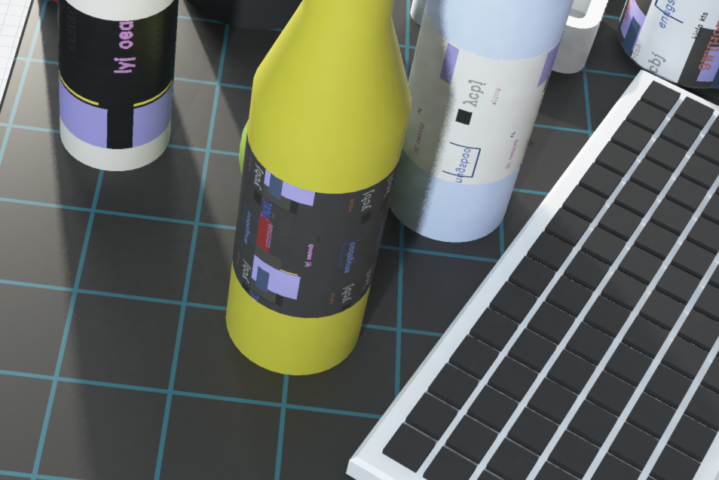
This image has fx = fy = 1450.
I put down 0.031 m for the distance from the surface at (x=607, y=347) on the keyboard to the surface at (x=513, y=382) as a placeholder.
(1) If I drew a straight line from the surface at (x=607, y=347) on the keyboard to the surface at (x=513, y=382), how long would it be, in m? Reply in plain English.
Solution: Taking depth into account, the surface at (x=607, y=347) on the keyboard and the surface at (x=513, y=382) are 0.049 metres apart.
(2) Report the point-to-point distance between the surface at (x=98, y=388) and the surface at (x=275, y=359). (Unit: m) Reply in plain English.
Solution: Going straight from the surface at (x=98, y=388) to the surface at (x=275, y=359) covers 0.076 metres.
